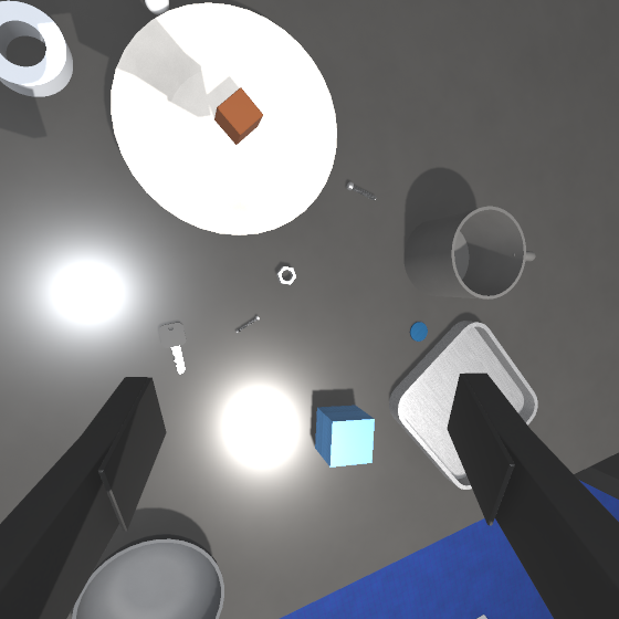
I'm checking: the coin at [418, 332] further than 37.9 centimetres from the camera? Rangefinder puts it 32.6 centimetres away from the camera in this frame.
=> No.
